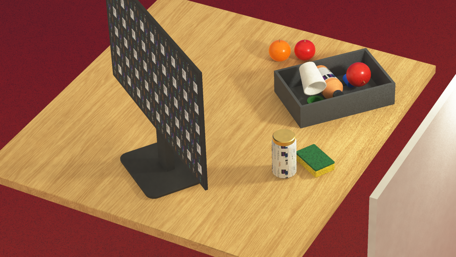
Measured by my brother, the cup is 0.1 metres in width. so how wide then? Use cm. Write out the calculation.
Actual span ≈ 10.0 cm, as given
Answer: 10.0 cm
